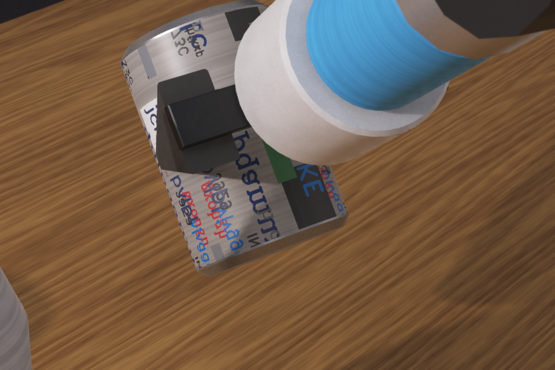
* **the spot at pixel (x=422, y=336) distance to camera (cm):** 69.5
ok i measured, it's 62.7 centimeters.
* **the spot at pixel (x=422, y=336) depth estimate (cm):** 62.7
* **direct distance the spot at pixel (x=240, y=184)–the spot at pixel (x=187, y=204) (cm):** 2.7
